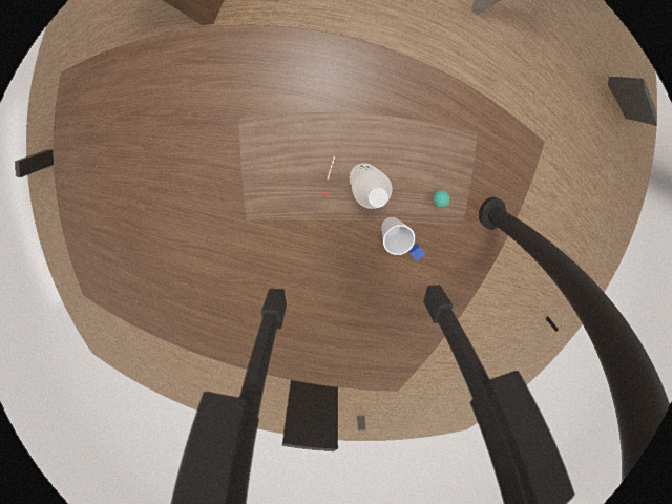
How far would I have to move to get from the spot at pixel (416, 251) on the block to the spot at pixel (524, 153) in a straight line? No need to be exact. 43 cm
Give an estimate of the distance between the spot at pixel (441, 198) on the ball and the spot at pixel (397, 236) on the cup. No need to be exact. 14 cm
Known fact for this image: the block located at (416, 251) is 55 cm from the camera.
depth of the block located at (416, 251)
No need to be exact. 55 cm
